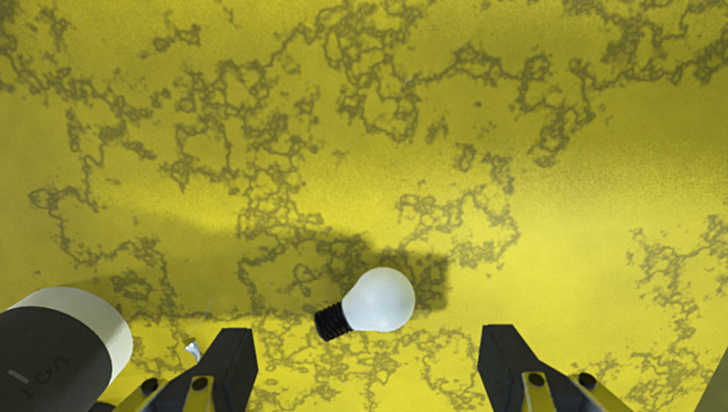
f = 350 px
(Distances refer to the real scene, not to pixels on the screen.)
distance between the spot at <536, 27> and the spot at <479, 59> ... 2.2 centimetres
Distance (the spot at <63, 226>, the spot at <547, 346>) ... 22.8 centimetres
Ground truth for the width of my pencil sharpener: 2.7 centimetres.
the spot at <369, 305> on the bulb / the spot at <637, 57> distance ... 13.8 centimetres
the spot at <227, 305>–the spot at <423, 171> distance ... 10.8 centimetres
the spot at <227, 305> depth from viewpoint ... 16.4 centimetres
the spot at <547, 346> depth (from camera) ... 17.4 centimetres
